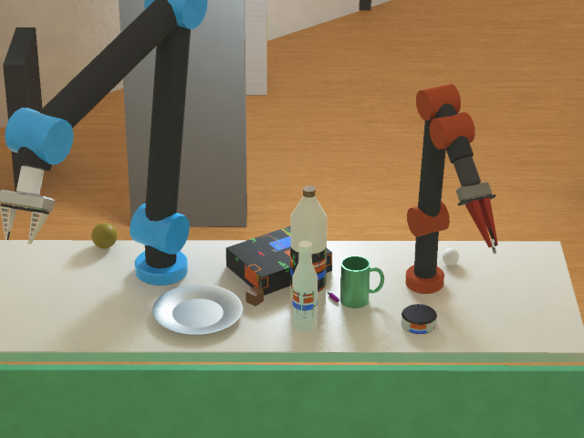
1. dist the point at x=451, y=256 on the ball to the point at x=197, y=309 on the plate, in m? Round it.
0.7
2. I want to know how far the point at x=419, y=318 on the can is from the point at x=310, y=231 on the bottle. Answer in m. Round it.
0.3
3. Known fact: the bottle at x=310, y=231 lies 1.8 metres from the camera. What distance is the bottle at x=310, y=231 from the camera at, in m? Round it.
1.8
